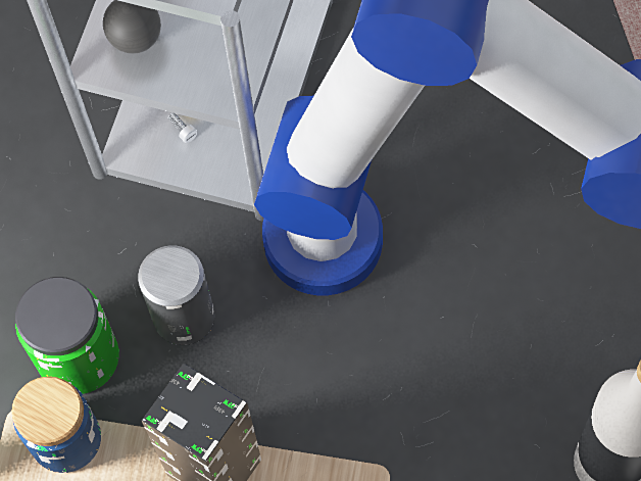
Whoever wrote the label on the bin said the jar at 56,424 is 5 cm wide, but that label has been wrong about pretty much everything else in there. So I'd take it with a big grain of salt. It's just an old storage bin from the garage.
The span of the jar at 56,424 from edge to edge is 7 cm.
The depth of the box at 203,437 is 148 cm.
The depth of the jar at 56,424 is 158 cm.
